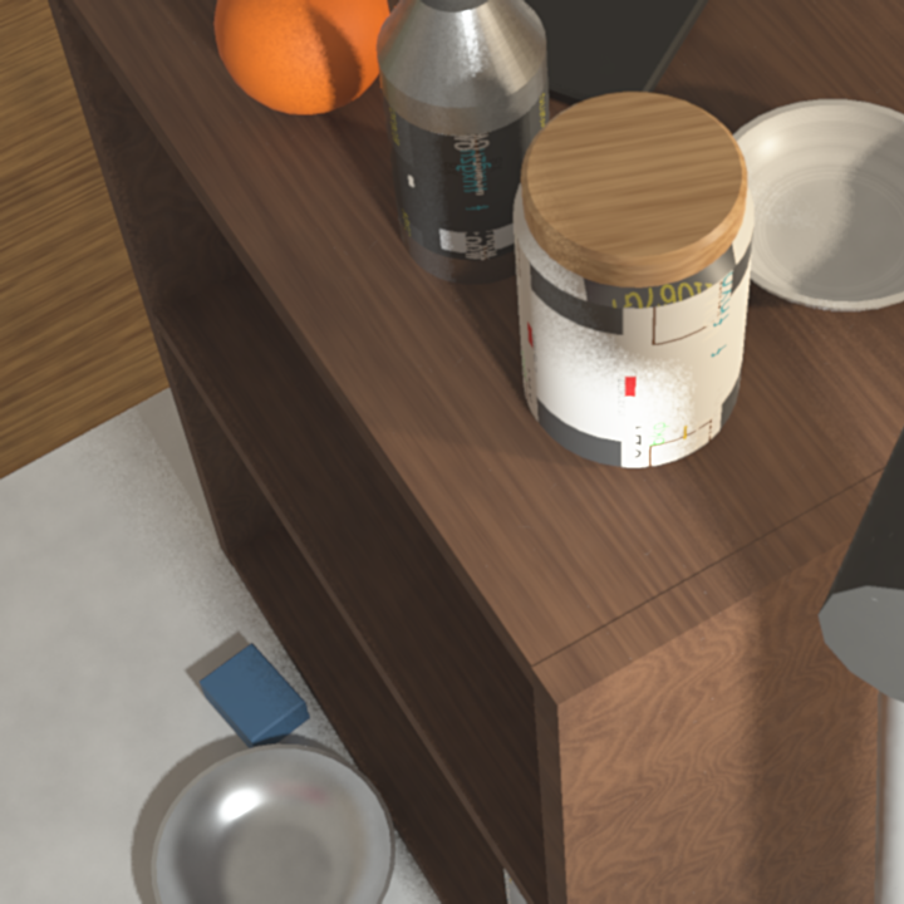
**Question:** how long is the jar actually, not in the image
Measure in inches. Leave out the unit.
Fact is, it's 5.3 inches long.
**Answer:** 5.3

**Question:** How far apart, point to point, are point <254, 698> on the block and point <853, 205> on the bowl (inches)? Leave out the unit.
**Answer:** 23.5

